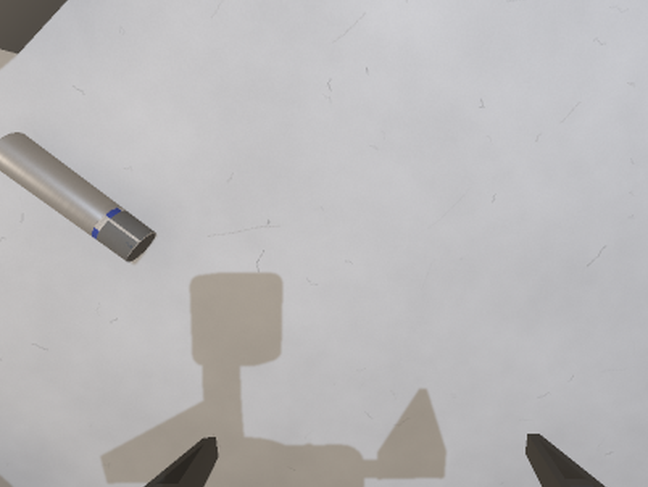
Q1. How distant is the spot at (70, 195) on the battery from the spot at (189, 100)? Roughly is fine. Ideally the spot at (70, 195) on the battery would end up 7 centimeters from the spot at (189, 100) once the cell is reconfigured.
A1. Just about 6 centimeters.

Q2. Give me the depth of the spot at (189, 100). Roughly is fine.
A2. Roughly 19 centimeters.

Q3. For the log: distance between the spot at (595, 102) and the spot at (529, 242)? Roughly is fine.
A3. It's about 7 centimeters.

